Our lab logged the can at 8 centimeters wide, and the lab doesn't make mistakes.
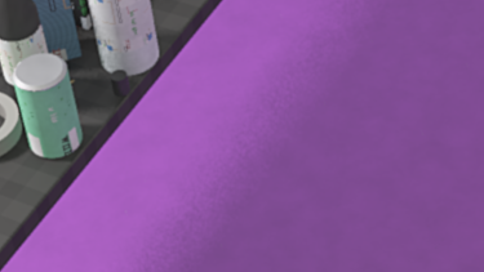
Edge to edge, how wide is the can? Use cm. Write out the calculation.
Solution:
Actual size = 8.0 cm (your figure)
Answer: 8.0 cm
